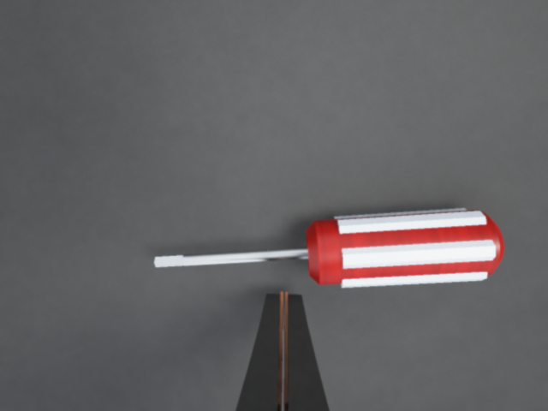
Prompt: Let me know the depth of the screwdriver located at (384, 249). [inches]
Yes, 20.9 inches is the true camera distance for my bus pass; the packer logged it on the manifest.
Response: 3.8 inches.

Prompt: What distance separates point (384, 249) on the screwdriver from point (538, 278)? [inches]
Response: 3 inches.

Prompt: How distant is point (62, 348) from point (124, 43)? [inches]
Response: 5.5 inches.

